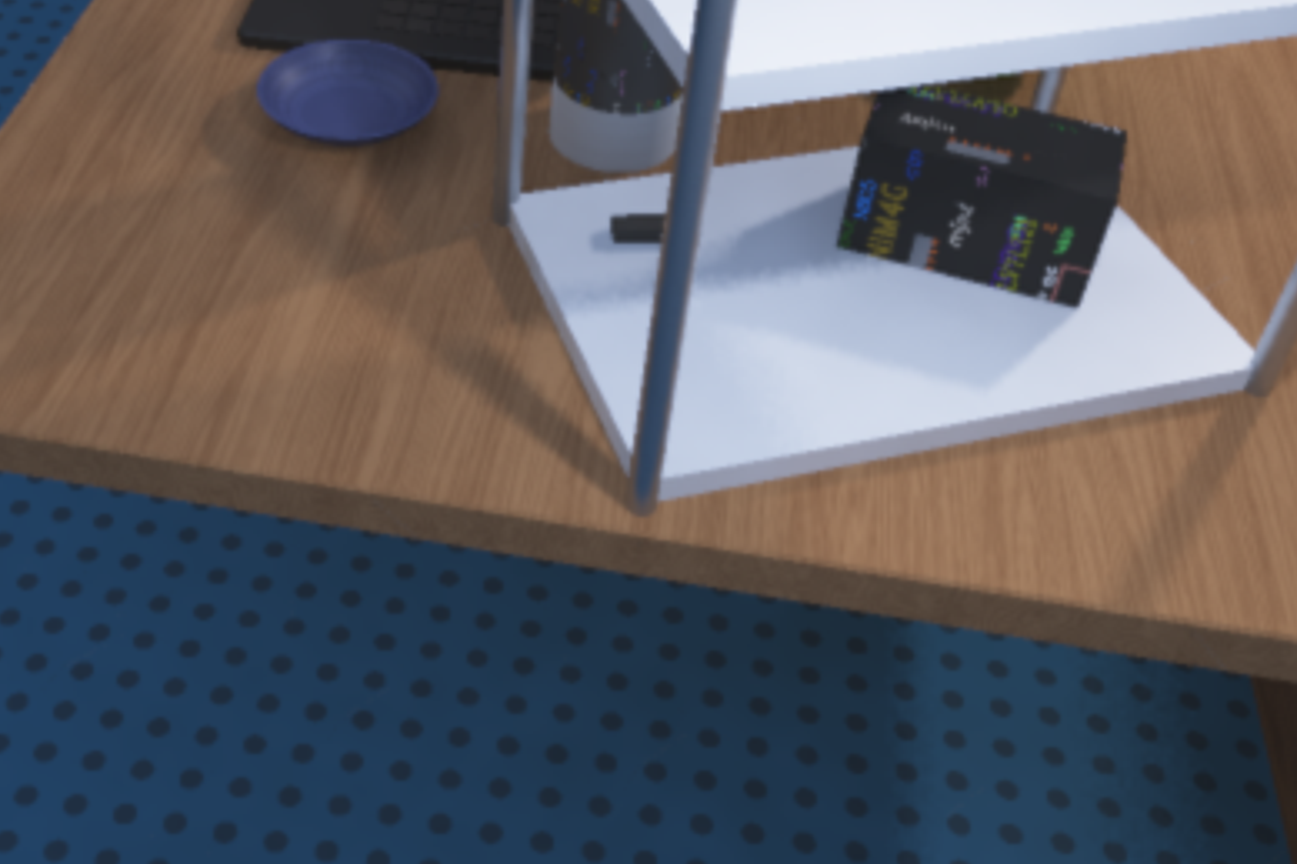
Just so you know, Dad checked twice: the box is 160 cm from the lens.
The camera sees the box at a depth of 160 cm.
